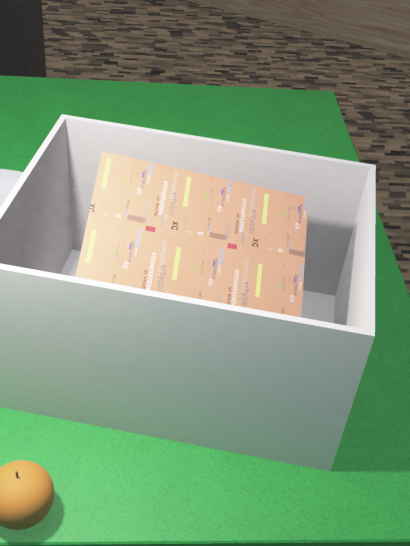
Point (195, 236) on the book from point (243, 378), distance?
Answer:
161 millimetres
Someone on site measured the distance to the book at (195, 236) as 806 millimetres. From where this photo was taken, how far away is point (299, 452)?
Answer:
829 millimetres
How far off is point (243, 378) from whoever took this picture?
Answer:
765 millimetres
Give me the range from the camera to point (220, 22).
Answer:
3571 millimetres
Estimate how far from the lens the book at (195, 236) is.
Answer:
806 millimetres
